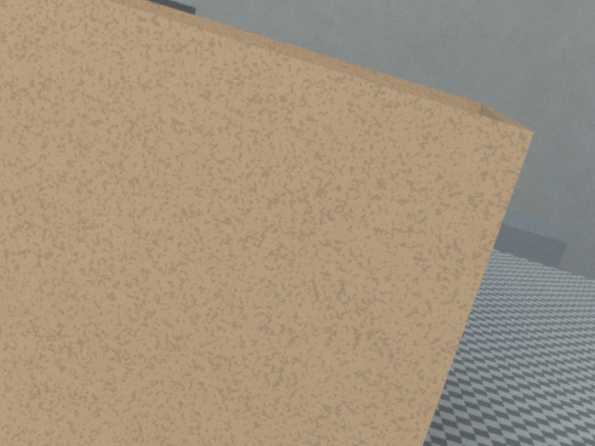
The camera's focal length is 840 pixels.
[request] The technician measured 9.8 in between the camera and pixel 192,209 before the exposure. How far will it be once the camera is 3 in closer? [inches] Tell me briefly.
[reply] That comes to 6.8 in.
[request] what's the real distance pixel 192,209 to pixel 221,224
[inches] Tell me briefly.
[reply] Measured point to point, pixel 192,209 and pixel 221,224 are 0.4 in apart.
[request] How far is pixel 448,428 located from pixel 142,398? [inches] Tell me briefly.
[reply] The vector from pixel 448,428 to pixel 142,398 has a length of 9.6 in.
